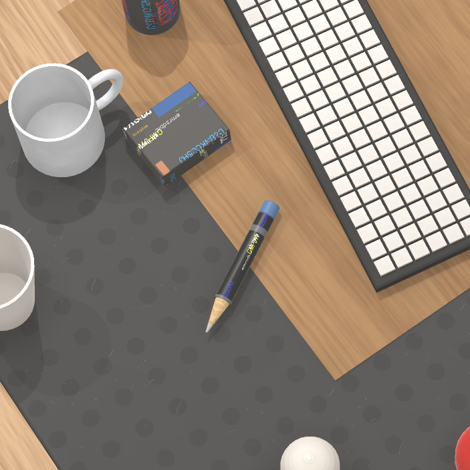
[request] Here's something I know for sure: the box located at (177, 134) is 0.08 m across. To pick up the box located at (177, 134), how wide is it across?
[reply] 0.08 m
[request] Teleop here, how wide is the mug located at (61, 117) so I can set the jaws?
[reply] 0.08 m
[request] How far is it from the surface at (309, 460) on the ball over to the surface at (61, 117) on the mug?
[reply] I get 0.43 m.
